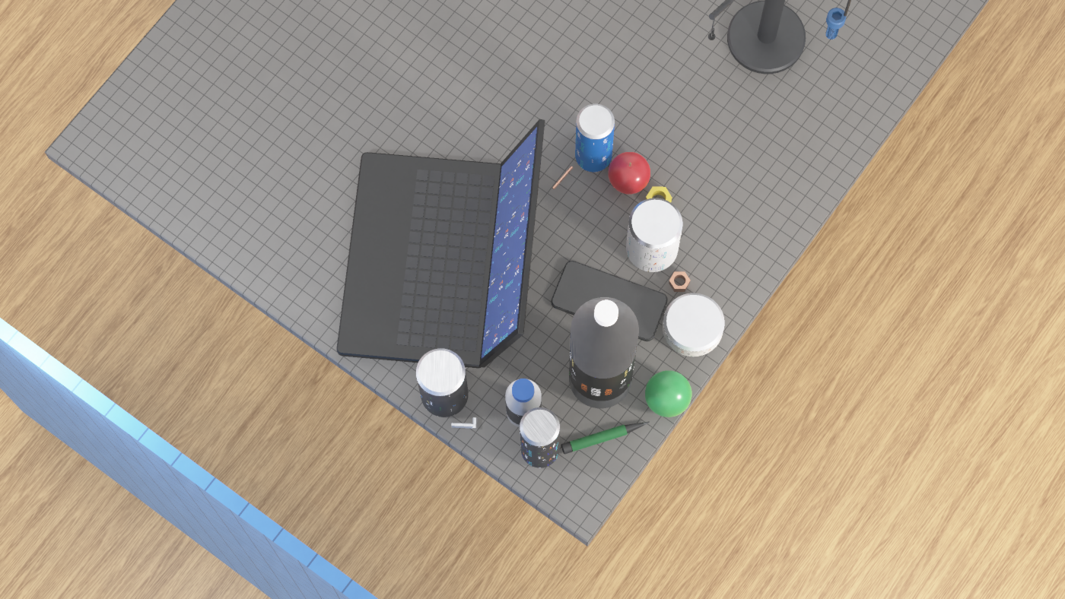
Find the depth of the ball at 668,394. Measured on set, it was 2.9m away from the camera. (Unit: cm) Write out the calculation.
Distance = 290.0 cm (given)
No estimate is needed, so the answer is 290.0 cm.
